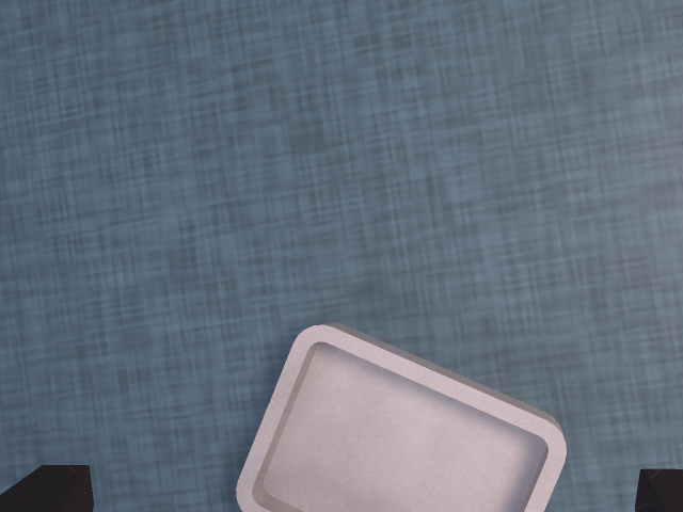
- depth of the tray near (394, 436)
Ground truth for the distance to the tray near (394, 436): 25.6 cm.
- 25.6 cm
